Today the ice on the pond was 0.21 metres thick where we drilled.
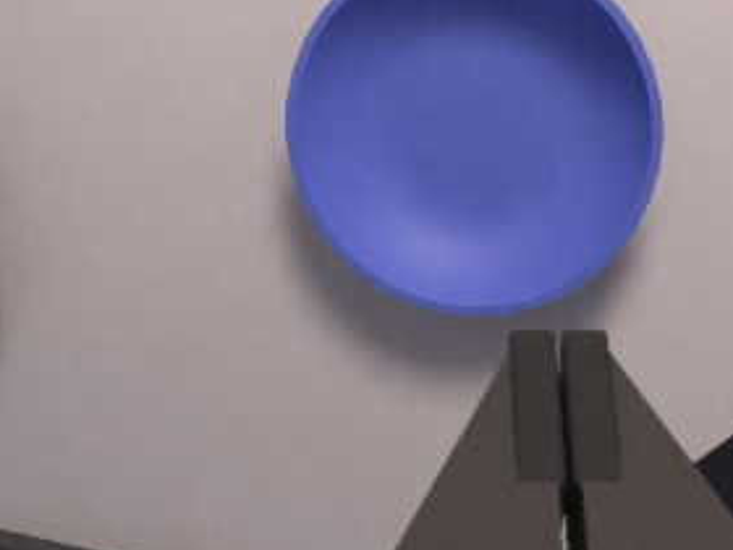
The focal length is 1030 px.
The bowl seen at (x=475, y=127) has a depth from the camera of 0.31 metres.
